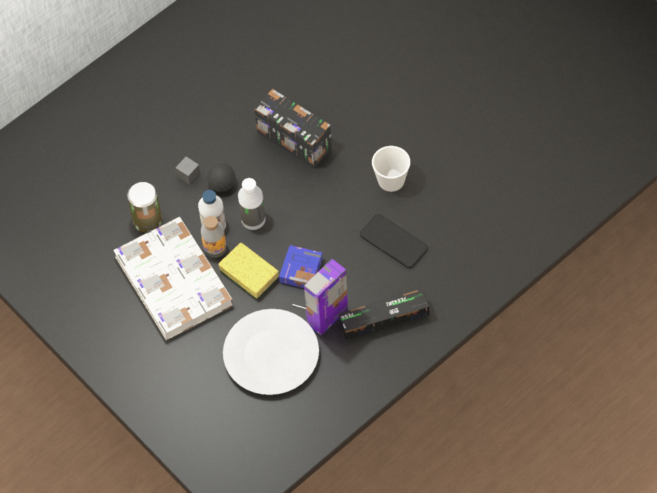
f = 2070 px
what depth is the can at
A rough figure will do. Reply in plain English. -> 4.6 meters or so.
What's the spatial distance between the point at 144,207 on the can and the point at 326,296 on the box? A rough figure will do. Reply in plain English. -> Somewhere around 0.5 meters.
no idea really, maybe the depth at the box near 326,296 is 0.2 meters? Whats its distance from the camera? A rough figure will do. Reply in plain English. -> Its depth is about 4.4 meters.
